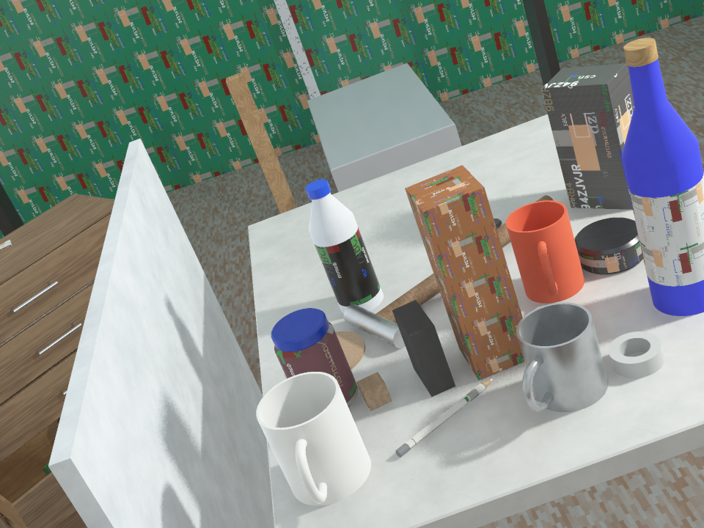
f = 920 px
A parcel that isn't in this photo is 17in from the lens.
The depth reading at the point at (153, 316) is 47.4in.
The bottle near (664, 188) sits 36.7in from the camera.
